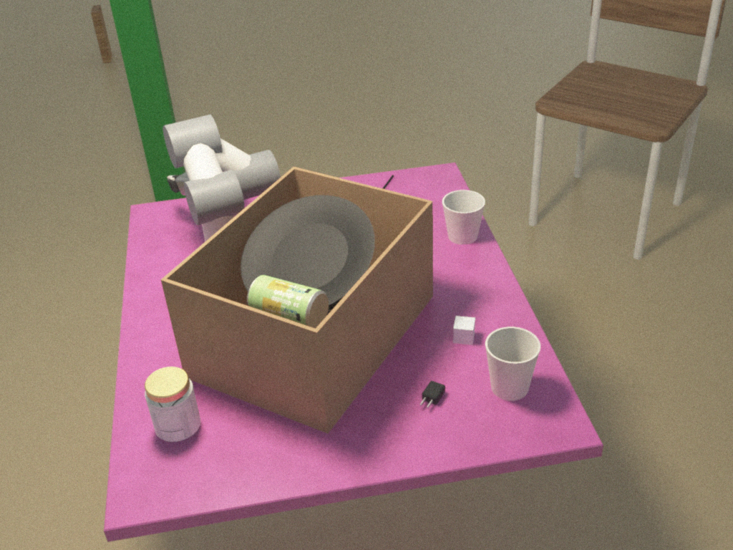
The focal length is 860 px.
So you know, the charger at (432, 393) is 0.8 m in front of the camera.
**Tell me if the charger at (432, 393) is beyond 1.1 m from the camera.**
No

